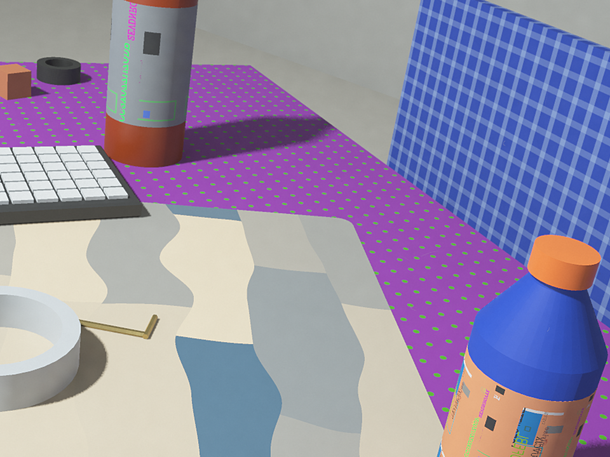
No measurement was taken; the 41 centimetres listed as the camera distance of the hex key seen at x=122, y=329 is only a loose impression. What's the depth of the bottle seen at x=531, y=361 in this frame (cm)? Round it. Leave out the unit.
40

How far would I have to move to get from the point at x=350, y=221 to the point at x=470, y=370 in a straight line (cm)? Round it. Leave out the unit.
36

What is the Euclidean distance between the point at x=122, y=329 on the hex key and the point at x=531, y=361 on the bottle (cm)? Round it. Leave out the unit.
27

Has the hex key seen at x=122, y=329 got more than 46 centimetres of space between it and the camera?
Yes.

